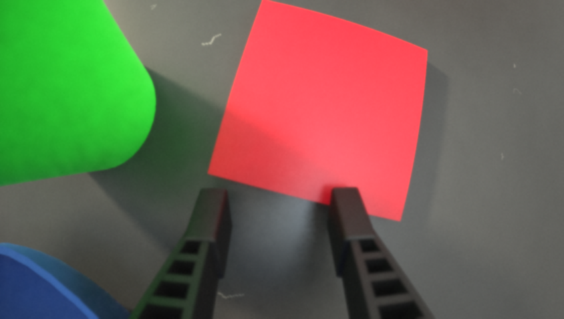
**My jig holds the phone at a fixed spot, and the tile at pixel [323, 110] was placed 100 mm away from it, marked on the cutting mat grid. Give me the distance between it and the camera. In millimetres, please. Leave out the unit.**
100

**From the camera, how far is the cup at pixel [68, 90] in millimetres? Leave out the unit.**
44

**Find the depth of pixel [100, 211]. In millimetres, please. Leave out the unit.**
100

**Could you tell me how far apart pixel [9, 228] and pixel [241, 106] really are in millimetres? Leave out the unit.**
137

